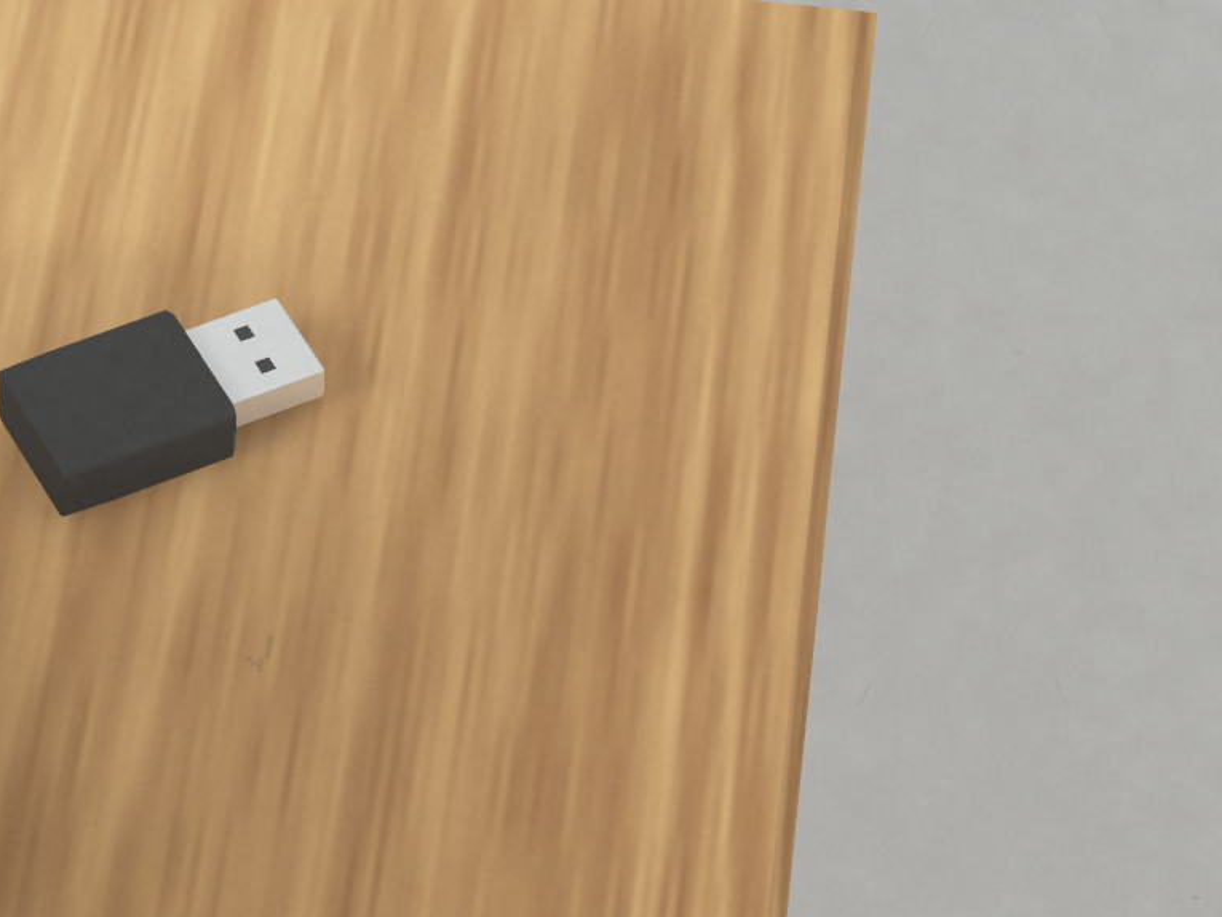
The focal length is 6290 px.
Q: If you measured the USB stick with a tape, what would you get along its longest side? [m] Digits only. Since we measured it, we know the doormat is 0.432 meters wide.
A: 0.034
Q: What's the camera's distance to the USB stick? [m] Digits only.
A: 0.684
